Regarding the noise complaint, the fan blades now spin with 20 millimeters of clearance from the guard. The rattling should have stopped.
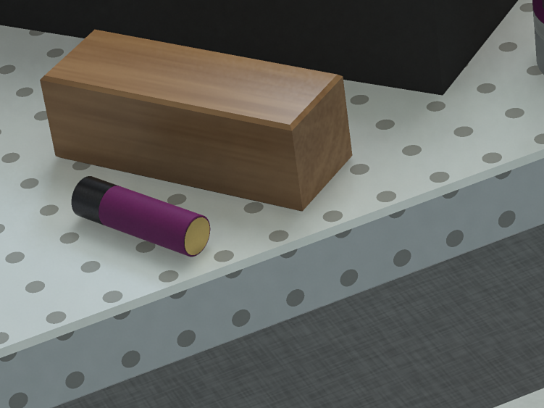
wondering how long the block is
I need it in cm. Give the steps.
Depth ≈ 82.4 cm
Endpoints: (42, 91), (350, 148)
Size in the image = √((350 - 42)² + (148 - 91)²) = 313 px
Focal length ≈ 2400 px
Physical size = depth · size in the image / focal length = 82.4 · 313 / 2400 = 10.7 cm
